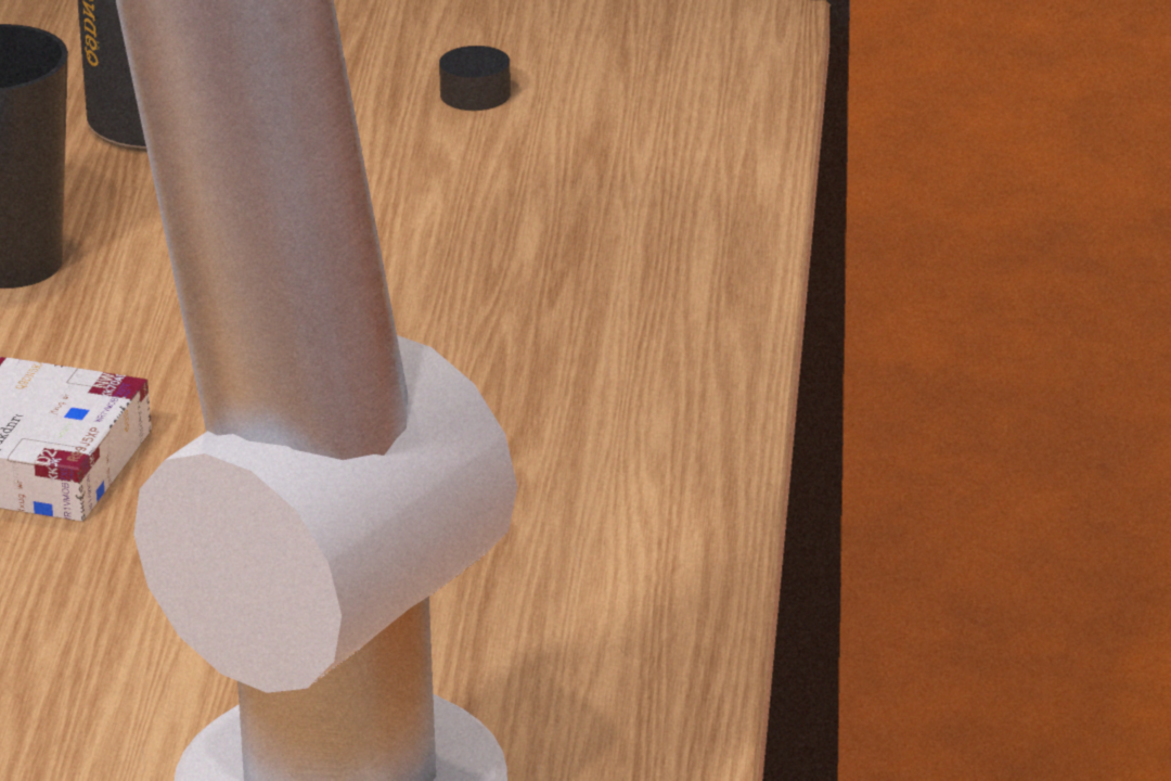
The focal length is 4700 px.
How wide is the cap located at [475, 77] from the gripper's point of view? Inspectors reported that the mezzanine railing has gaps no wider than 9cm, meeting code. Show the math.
Distance ≈ 236.9 cm
Endpoints: (439, 78), (510, 78)
Apparent size = 510 - 439 = 71 px
Physical size = distance * apparent size / focal length = 236.9 * 71 / 4700 = 3.6 cm
